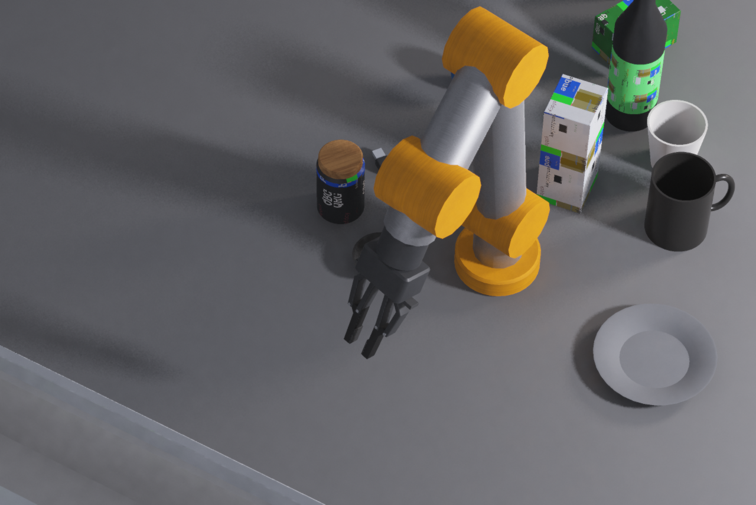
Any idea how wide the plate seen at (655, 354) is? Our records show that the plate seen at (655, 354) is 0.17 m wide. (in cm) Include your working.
True size ≈ 17.0 cm (given)
So the width is 17.0 cm.
